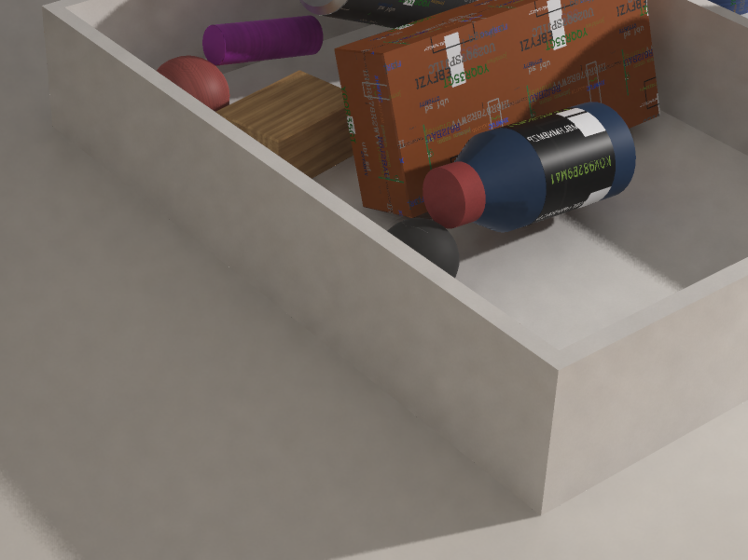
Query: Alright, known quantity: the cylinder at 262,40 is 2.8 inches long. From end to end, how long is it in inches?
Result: 2.8 inches.
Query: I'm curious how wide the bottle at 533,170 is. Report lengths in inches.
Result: Around 1.9 inches.
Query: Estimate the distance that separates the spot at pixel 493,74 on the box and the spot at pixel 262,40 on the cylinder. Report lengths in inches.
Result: Around 5.6 inches.
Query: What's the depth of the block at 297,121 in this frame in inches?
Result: Around 33.4 inches.
